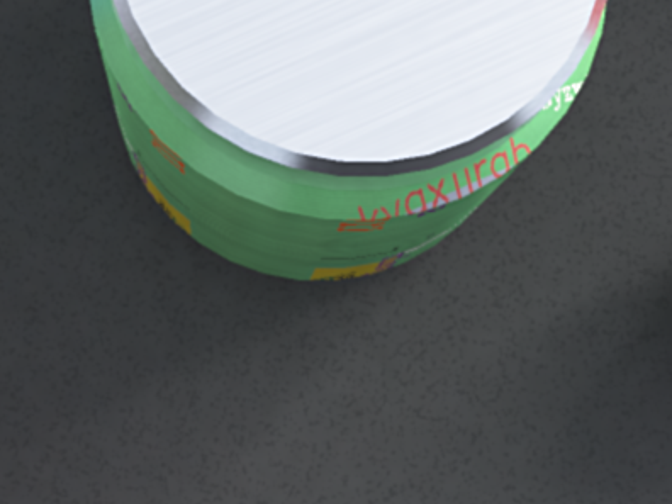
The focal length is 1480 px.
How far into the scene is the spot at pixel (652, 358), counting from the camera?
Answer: 32.9 cm
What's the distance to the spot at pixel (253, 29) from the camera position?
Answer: 22.8 cm
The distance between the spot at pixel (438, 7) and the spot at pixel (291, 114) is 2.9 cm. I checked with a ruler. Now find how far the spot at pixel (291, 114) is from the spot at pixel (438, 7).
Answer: 2.9 cm
